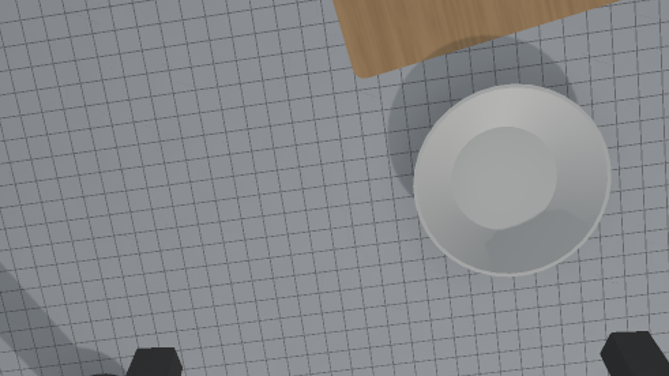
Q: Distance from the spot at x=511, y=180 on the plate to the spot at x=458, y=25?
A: 13.8 centimetres
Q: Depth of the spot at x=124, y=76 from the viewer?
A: 40.8 centimetres
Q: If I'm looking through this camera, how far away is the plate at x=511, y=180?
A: 40.7 centimetres
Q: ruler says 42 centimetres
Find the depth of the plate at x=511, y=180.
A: 42 centimetres
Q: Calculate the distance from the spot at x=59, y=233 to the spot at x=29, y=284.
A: 5.9 centimetres
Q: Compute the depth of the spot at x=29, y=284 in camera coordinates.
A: 46.1 centimetres
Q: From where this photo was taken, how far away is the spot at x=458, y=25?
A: 40 centimetres
